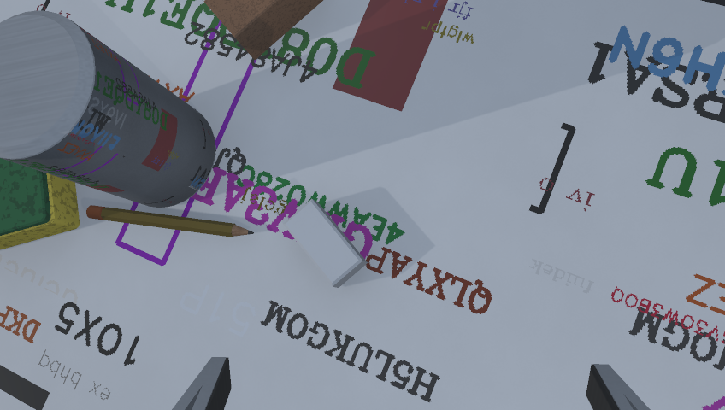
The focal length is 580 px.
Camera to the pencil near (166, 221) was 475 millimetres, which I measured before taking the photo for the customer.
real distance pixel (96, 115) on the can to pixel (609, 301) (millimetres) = 354
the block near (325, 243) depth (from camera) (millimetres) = 432
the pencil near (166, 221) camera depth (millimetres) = 475
